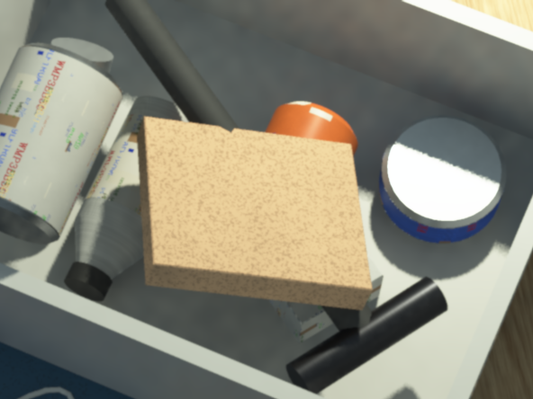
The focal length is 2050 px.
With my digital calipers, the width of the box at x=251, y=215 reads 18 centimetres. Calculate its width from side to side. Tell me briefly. From what you told me, 18 centimetres.
